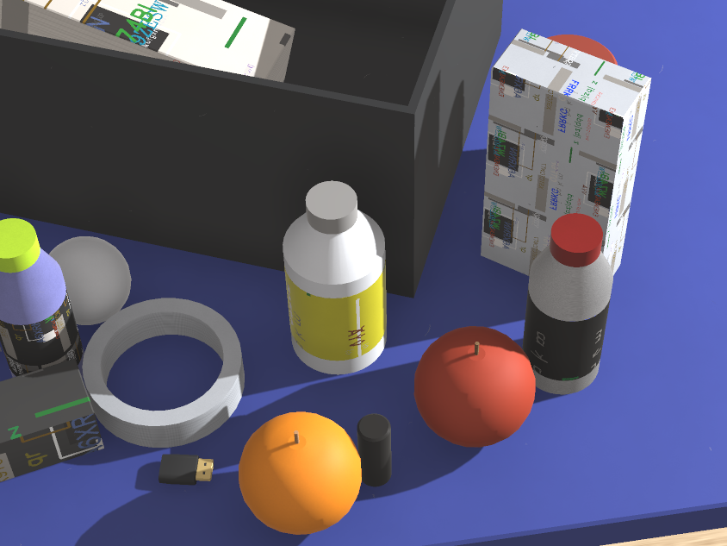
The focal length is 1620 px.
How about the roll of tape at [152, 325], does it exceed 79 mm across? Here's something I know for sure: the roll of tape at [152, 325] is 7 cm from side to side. no
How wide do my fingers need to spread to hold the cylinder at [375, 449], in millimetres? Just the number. 14
